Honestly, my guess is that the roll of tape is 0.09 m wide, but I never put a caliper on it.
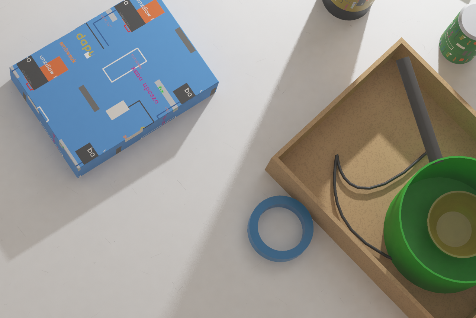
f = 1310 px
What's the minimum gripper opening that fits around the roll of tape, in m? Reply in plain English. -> That'd be about 0.1 m.
